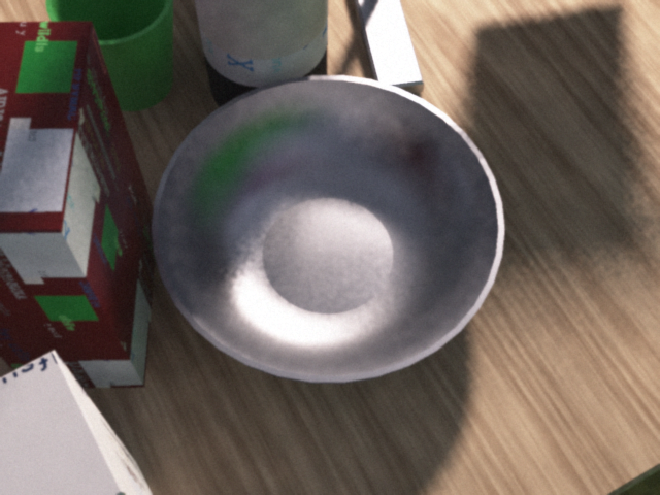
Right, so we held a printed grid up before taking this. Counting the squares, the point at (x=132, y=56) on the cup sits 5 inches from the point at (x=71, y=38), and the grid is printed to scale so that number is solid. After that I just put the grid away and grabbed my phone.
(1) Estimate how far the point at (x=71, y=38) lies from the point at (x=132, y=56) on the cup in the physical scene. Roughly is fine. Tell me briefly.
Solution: 5 inches
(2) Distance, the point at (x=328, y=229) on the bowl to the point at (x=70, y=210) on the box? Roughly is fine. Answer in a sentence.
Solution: It comes to 7 inches.
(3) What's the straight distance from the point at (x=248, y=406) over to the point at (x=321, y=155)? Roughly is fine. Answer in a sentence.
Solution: I get 6 inches.
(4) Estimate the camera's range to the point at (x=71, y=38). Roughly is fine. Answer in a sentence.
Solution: It's 13 inches away.
